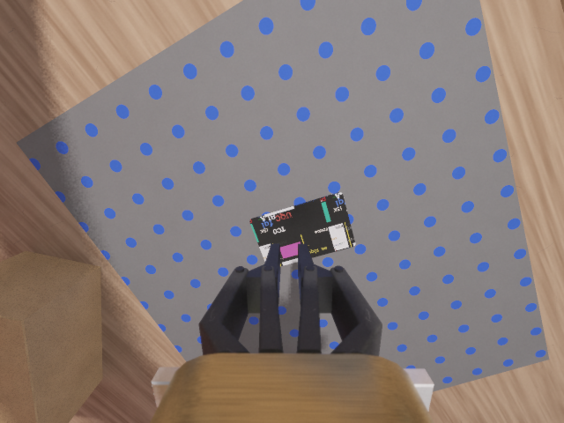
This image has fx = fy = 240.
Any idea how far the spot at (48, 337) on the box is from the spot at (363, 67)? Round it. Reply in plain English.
It comes to 13 inches.
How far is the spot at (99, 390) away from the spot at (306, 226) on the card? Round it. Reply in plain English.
About 13 inches.
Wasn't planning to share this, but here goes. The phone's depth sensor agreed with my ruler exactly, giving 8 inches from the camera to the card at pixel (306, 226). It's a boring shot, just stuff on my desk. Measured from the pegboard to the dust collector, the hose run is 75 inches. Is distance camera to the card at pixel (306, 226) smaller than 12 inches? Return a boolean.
True
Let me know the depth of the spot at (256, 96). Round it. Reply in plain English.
It's 7 inches away.
